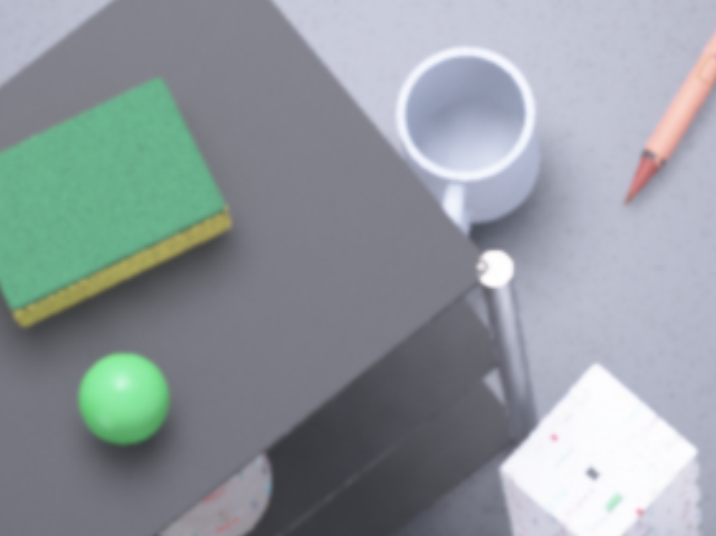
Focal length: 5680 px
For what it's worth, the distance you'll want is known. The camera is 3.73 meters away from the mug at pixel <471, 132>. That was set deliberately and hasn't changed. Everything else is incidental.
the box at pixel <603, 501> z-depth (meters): 3.39
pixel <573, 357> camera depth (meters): 3.69
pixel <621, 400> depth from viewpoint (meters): 3.41
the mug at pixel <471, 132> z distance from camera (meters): 3.73
